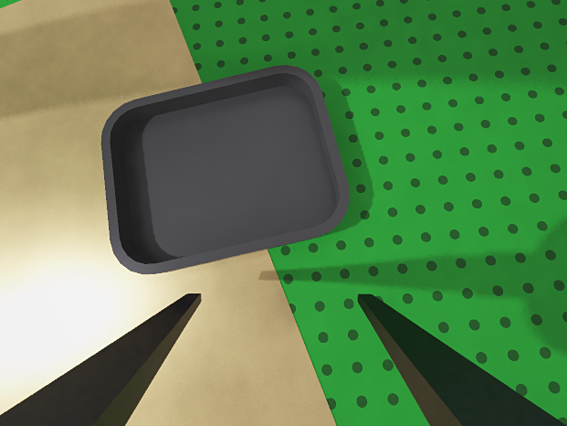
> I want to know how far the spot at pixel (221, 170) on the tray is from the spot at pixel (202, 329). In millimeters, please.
104 mm
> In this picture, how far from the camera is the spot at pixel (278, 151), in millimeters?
159 mm
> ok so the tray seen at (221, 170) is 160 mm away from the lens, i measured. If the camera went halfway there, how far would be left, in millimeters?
80 mm
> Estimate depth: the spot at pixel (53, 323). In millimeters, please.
153 mm
